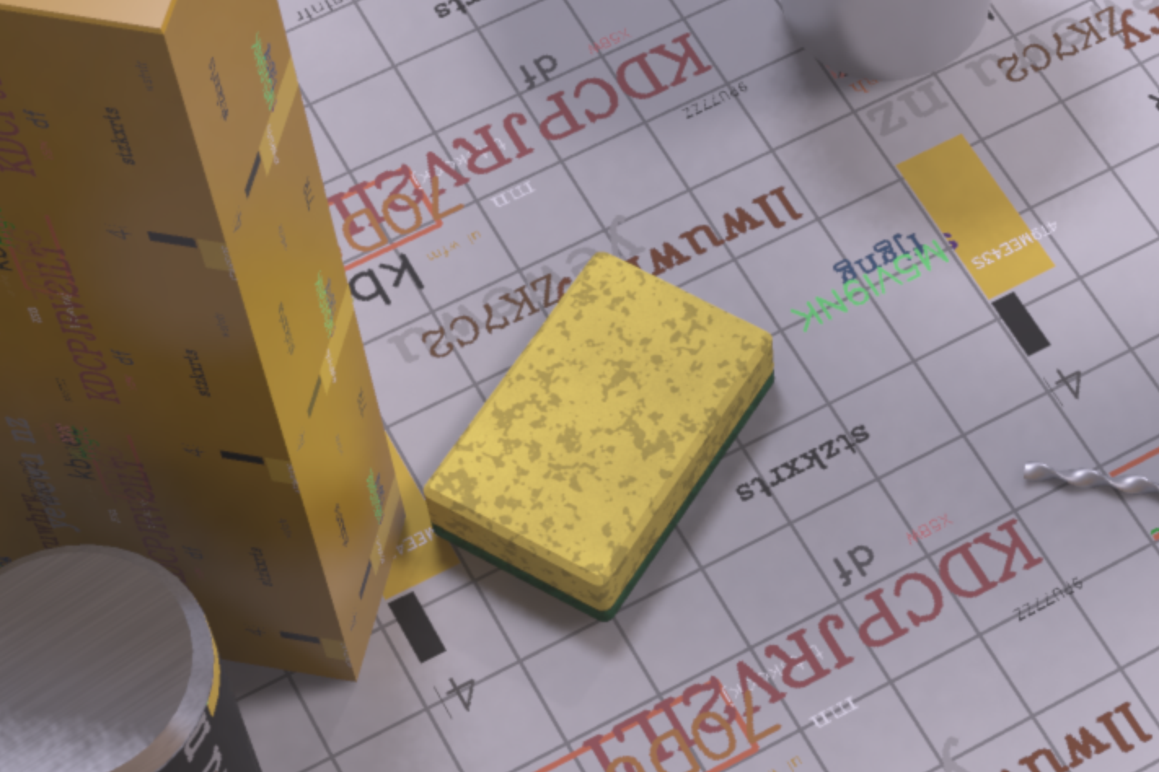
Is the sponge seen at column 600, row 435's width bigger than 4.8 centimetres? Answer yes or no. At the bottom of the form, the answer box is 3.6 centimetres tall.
yes

